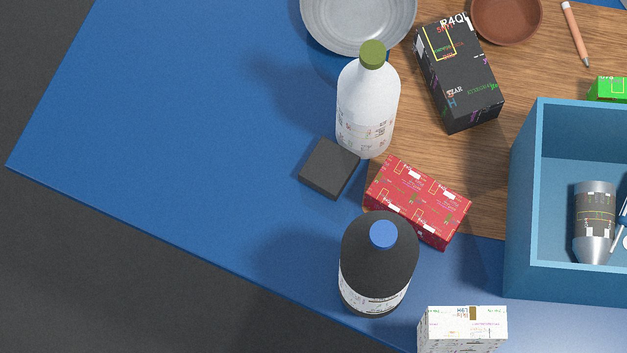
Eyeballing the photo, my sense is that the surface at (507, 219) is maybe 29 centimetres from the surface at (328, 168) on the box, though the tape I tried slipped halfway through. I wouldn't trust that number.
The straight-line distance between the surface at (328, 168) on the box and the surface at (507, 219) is 24 centimetres.
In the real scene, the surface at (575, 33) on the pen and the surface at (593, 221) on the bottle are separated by 28 centimetres, point to point.
